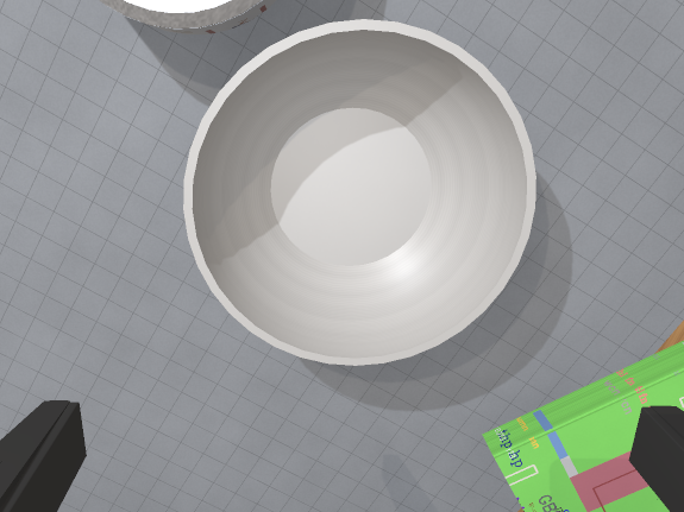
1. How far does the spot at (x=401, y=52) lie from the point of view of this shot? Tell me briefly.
The camera is 19 cm from the spot at (x=401, y=52).
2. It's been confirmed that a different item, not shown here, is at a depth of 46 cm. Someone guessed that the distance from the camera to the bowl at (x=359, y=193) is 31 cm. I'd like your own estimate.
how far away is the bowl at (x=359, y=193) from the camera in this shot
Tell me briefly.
Close to 22 cm.
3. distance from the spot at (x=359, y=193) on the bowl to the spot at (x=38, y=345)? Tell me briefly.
15 cm
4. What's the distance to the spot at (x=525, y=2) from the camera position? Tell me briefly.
The depth is 21 cm.
